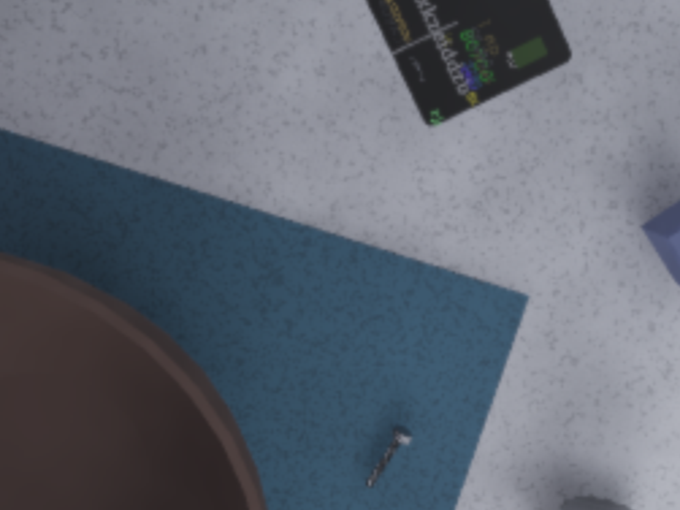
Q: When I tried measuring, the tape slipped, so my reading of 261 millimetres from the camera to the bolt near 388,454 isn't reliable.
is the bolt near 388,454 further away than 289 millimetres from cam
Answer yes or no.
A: No
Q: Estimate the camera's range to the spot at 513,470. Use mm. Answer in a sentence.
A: I'd estimate 247 millimetres.
